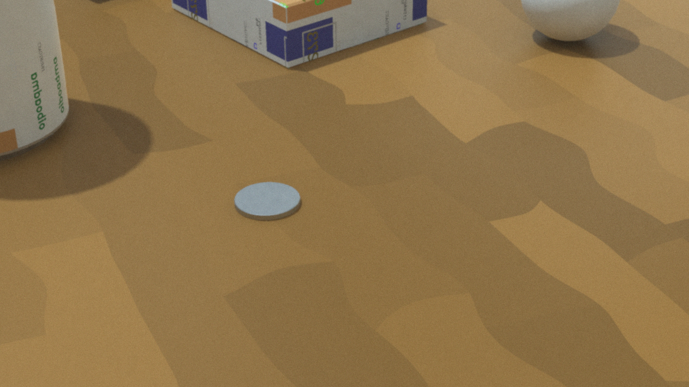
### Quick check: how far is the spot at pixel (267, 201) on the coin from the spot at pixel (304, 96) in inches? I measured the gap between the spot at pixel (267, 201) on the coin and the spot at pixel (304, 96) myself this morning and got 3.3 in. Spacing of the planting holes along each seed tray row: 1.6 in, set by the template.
3.3

